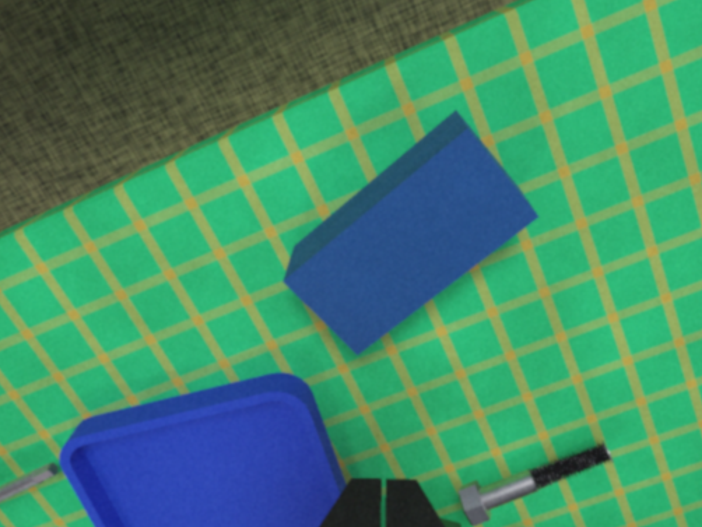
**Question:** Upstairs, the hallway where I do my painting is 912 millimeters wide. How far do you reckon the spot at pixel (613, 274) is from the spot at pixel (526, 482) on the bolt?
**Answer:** 114 millimeters

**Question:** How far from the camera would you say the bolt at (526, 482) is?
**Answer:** 336 millimeters

